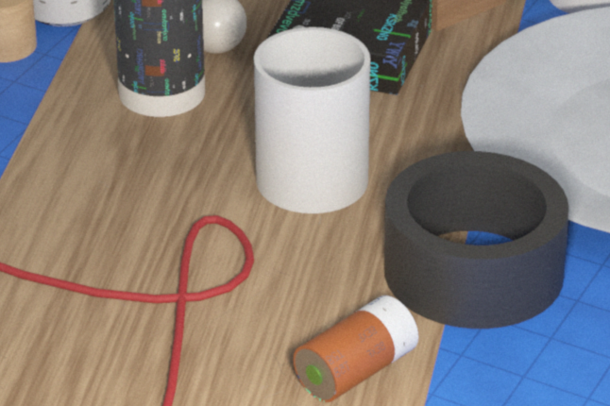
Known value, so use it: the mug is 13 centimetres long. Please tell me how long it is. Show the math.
Physical size ≈ 13.0 cm (as stated)
No estimate is needed, so the answer is 13.0 cm.
